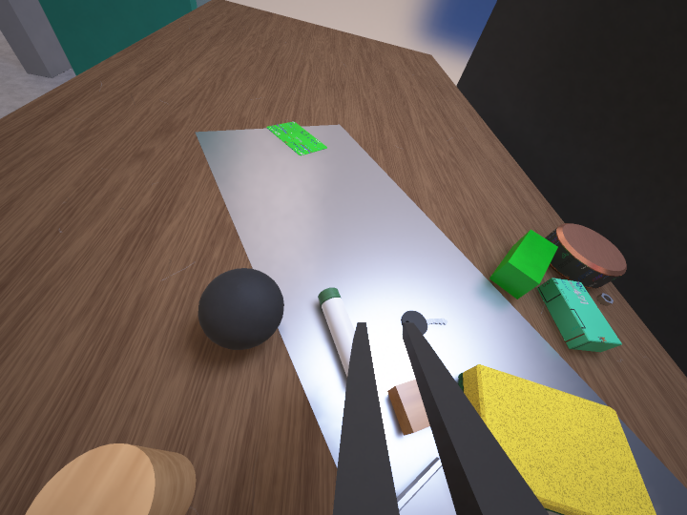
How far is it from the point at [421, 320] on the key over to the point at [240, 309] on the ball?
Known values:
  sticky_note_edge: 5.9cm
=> 16cm
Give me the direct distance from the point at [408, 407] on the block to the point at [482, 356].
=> 9.9cm
